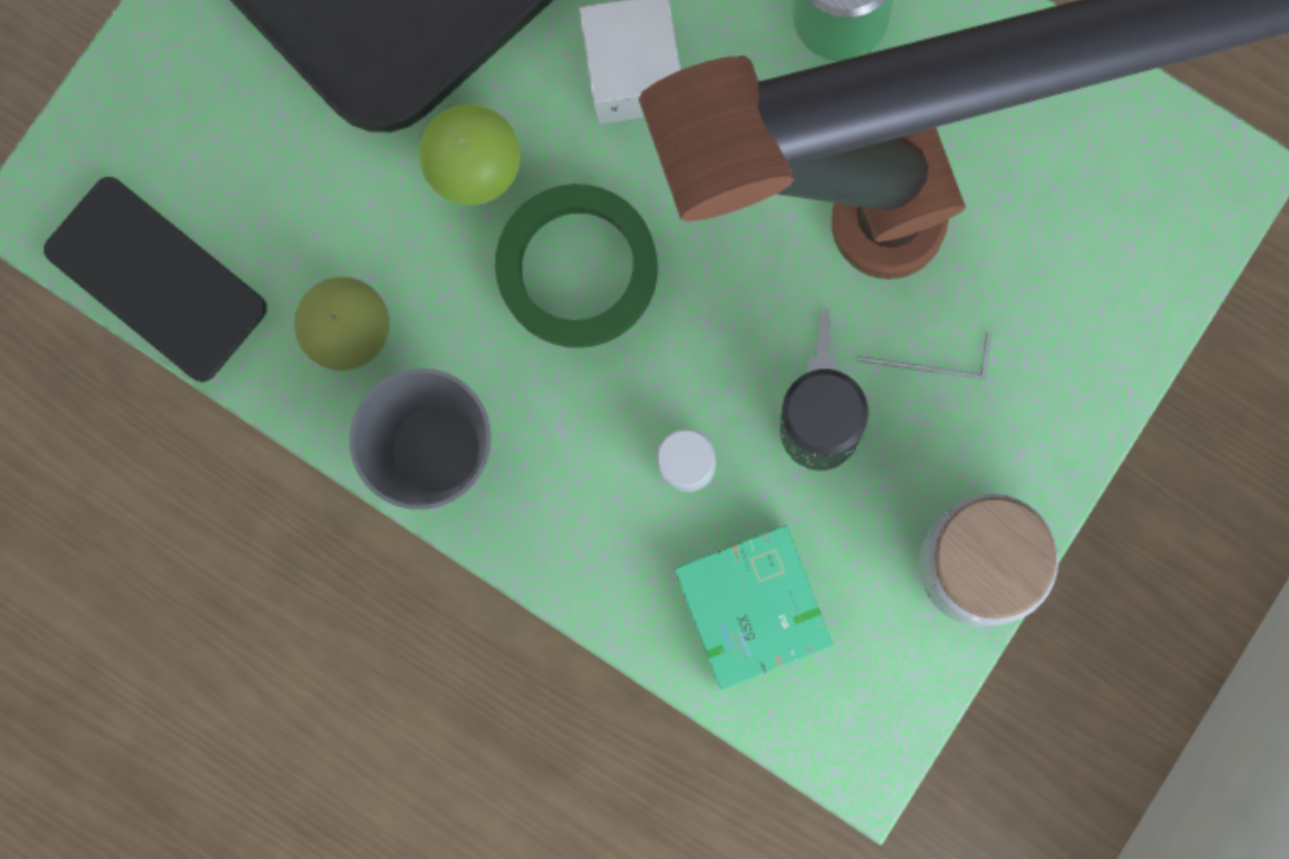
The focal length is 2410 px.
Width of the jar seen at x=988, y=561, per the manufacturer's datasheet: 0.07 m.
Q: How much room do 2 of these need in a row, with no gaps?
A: 0.14 m.
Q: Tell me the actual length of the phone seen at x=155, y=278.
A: Roughly 0.12 m.
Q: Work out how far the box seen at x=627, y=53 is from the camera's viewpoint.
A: Roughly 1.3 m.
